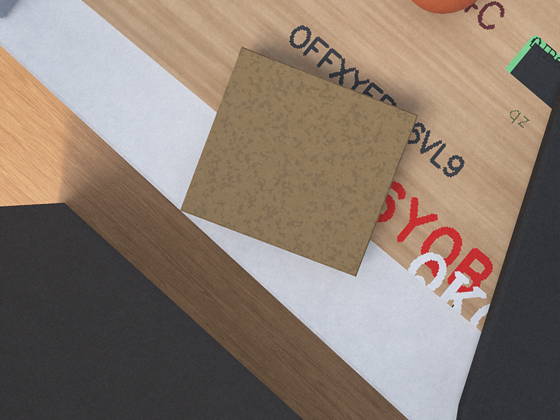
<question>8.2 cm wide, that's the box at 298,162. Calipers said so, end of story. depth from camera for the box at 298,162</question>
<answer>24.8 cm</answer>
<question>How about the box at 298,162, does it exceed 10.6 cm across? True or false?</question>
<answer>false</answer>
